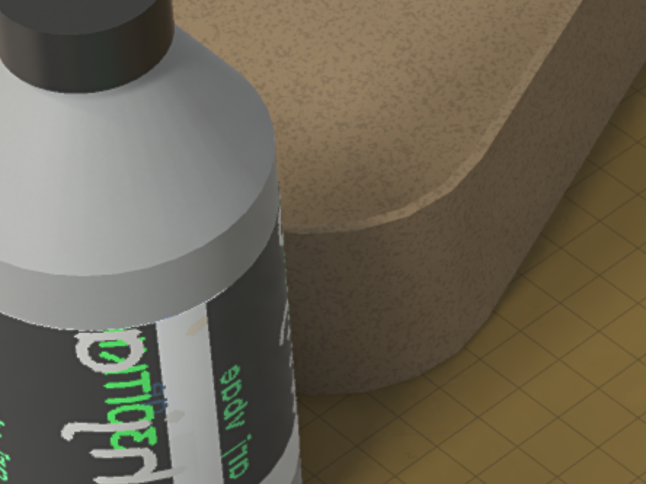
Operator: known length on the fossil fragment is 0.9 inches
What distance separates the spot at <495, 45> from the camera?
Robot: ~33.9 inches
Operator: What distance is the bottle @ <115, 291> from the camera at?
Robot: ~27.5 inches
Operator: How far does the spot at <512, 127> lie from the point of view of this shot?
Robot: ~31.2 inches
